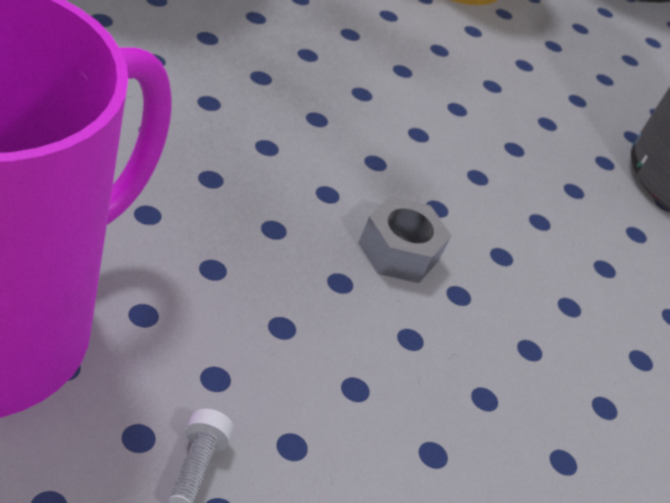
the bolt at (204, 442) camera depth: 31.5 centimetres.
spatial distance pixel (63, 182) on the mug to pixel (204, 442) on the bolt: 10.7 centimetres.
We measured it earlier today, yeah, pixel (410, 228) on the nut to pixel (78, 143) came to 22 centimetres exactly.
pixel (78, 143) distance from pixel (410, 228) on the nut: 22 centimetres.
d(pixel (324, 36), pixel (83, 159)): 31.6 centimetres.
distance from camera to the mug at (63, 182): 27.2 centimetres.
